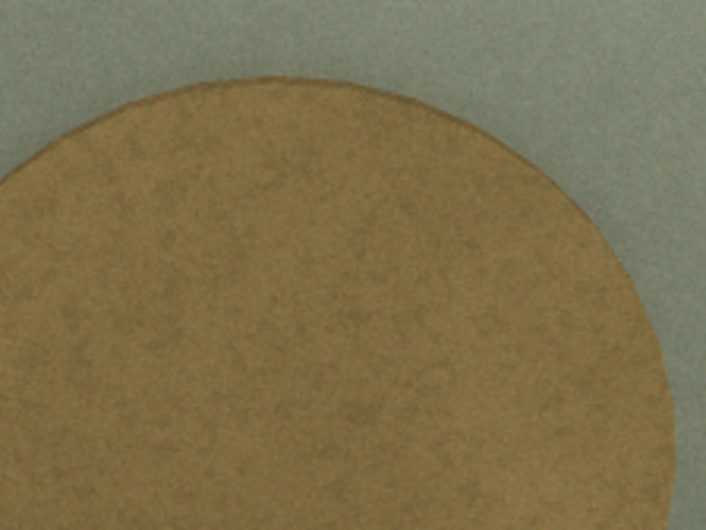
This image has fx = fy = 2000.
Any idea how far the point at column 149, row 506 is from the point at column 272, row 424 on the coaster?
0.8 in
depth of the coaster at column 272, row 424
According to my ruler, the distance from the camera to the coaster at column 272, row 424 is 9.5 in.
9.5 in
